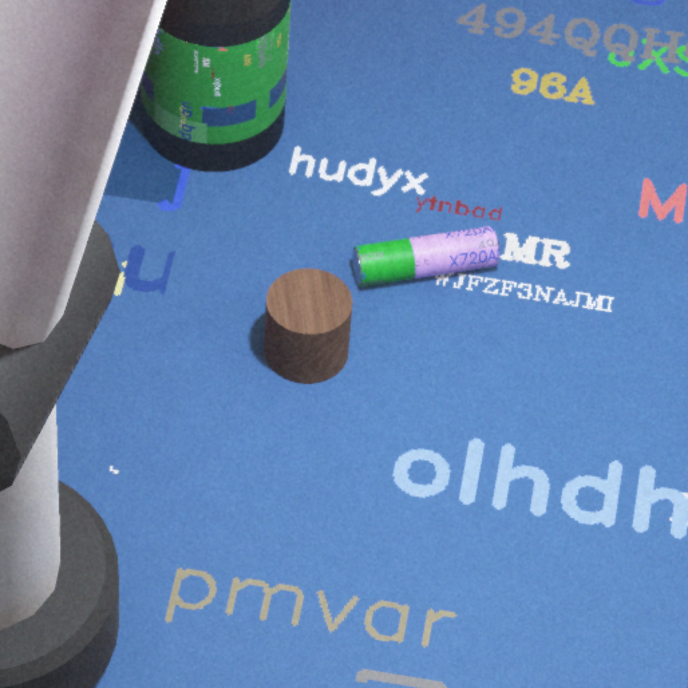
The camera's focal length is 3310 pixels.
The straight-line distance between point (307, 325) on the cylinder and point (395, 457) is 53 mm.
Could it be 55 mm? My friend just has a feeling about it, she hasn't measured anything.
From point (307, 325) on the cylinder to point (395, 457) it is 53 mm.
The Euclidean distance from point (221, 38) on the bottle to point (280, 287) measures 90 mm.
